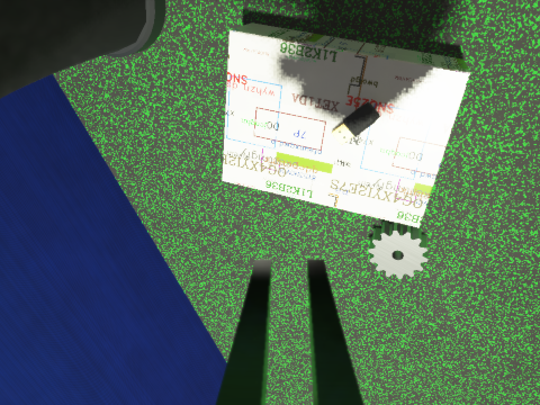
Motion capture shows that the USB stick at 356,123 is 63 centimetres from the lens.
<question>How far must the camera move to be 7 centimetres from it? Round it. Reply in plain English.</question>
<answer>That would be 56 centimetres.</answer>
